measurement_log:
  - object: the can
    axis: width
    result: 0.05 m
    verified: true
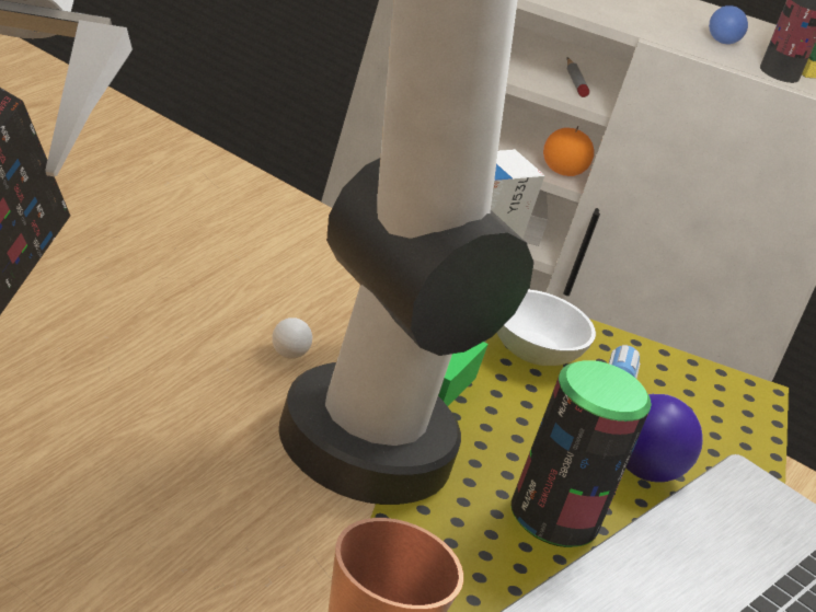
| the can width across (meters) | 0.05 |
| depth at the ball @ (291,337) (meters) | 1.08 |
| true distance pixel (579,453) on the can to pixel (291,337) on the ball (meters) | 0.2 |
